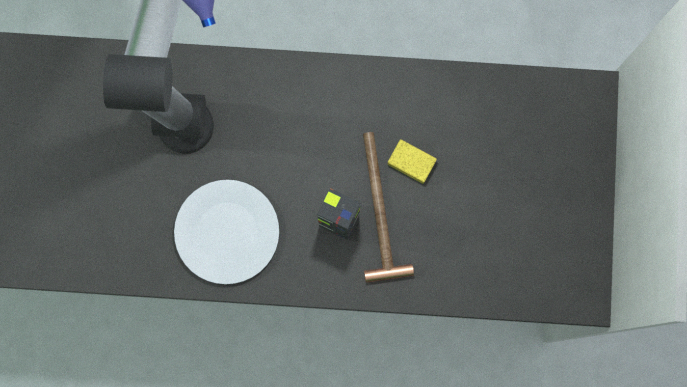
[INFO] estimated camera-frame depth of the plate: 9 ft
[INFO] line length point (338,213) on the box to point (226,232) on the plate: 1 ft
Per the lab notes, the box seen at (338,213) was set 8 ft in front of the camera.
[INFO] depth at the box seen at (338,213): 8 ft
